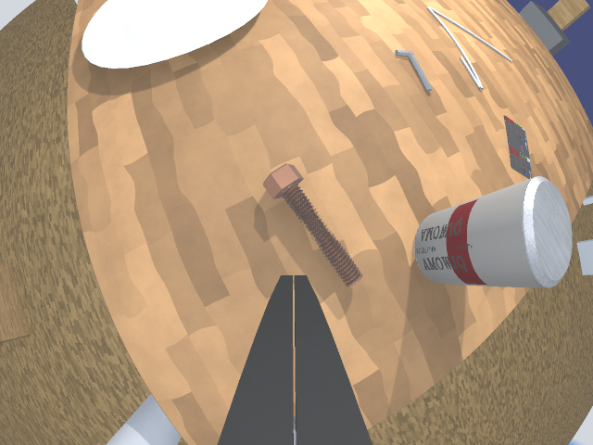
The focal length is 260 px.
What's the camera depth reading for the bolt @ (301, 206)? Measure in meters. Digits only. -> 0.187
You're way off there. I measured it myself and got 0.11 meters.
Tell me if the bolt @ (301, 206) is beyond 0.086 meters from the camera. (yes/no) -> yes
